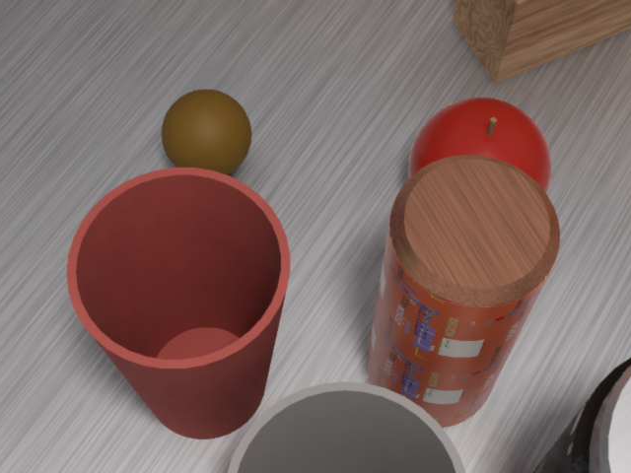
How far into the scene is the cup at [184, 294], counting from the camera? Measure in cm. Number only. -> 43.2
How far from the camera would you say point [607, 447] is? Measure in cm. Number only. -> 28.5
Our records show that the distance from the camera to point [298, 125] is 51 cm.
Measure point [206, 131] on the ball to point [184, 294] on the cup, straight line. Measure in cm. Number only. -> 7.4
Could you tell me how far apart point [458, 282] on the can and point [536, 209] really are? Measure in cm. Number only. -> 3.6
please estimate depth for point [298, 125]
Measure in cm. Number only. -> 51
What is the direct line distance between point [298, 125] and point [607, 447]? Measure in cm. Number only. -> 26.3
